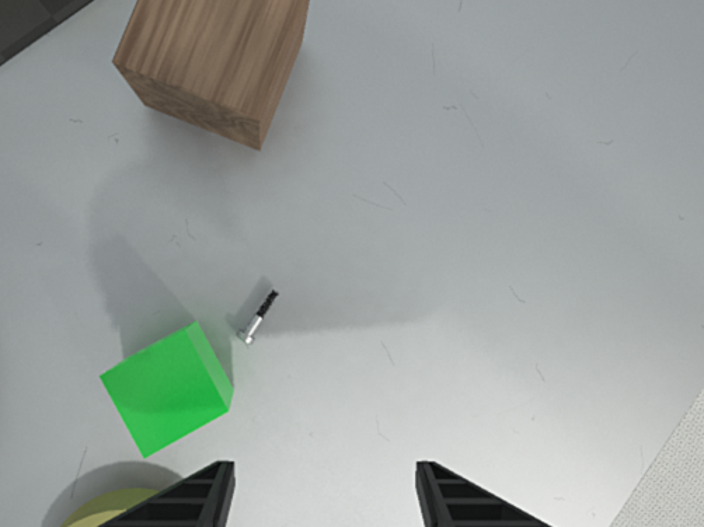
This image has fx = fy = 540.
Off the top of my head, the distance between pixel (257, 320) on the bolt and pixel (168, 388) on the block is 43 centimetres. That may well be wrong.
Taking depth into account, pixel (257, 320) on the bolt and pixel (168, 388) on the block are 4.4 centimetres apart.
